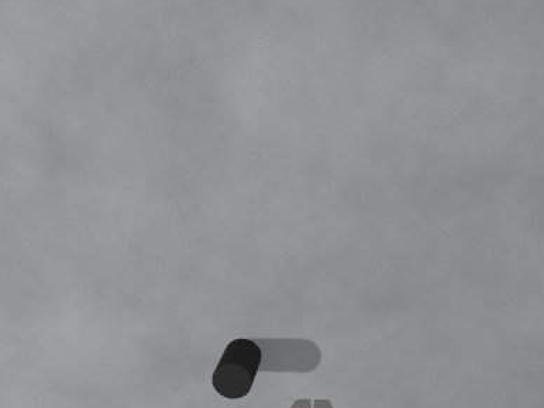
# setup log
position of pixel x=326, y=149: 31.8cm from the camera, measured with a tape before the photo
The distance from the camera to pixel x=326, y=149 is 31.8cm.
